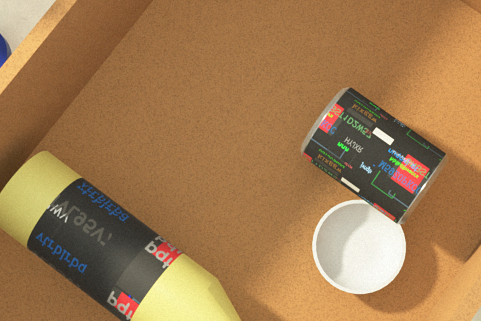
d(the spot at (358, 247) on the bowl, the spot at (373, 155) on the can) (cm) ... 10.5
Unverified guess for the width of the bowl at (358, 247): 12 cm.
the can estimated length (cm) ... 10.8
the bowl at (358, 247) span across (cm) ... 8.1
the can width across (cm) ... 7.2
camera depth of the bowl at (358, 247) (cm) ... 98.7
